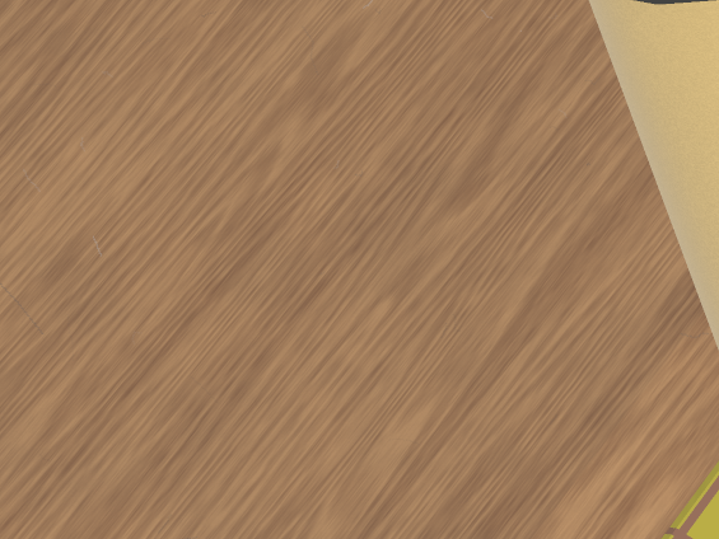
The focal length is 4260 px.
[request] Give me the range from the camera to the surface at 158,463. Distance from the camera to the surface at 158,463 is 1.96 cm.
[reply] That 1.96 cm doesn't fit this picture. I'd estimate 1.96 metres.
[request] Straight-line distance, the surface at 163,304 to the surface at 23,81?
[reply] 0.14 metres
